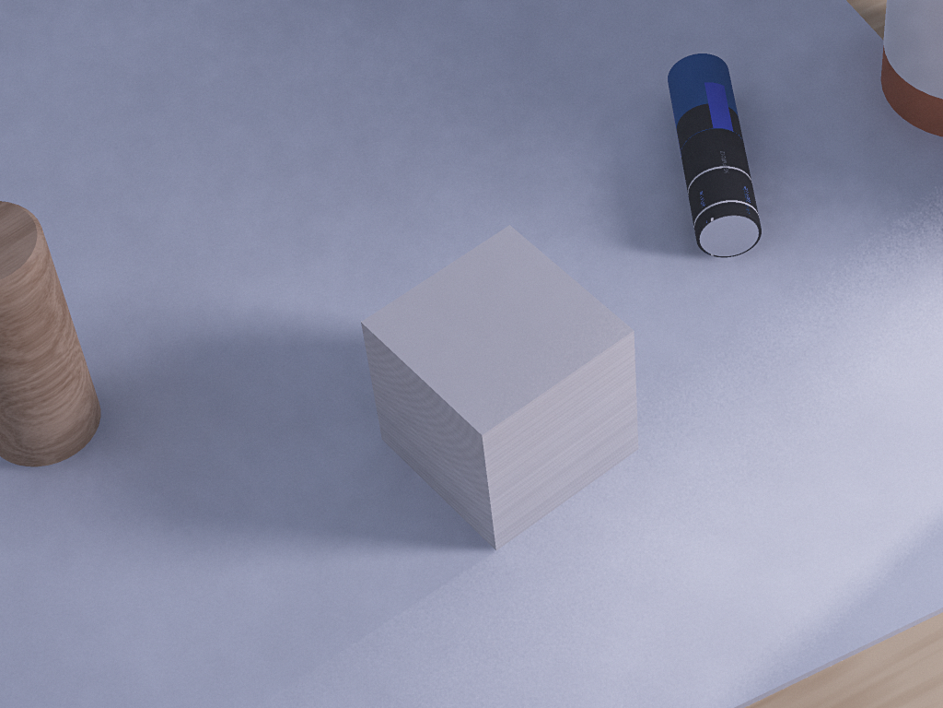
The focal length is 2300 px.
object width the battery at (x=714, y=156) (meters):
0.018
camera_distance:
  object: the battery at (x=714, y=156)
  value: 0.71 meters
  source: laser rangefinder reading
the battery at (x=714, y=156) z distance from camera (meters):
0.71
